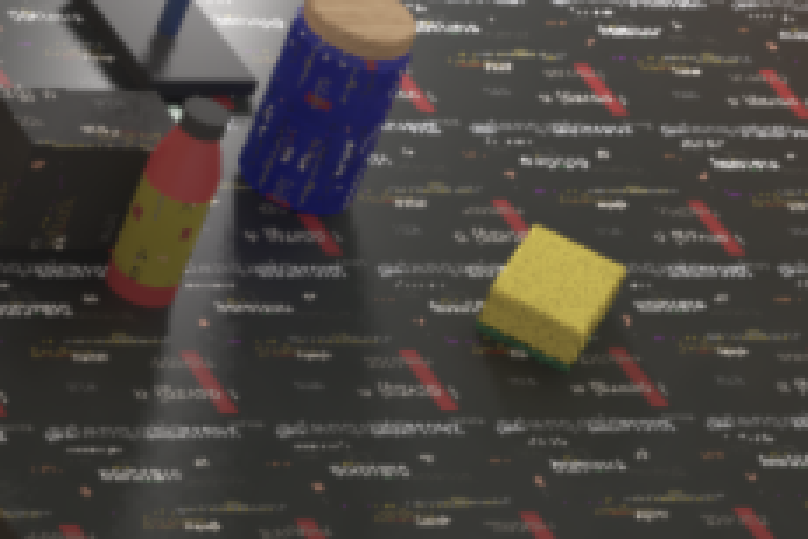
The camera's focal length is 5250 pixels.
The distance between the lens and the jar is 3.36 m.
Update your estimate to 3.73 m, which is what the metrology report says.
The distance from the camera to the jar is 3.73 m.
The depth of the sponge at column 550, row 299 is 3.71 m.
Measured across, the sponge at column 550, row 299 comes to 0.08 m.
